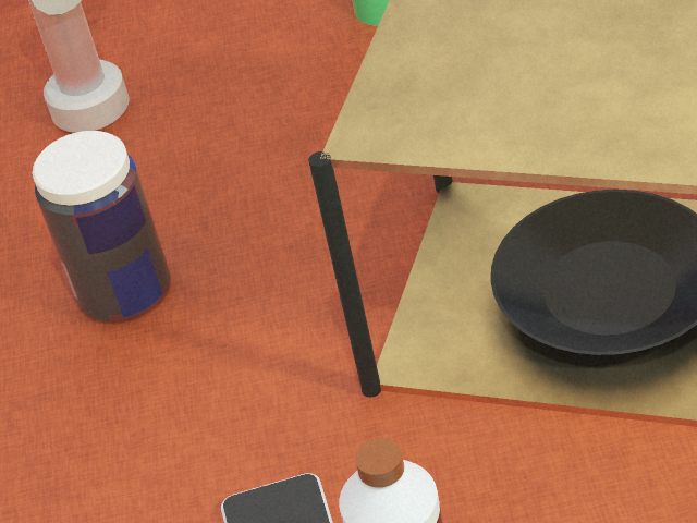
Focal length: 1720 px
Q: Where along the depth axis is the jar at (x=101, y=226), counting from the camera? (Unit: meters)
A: 1.34 metres.
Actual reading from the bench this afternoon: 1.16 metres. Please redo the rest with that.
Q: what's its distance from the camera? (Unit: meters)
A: 1.16 metres.
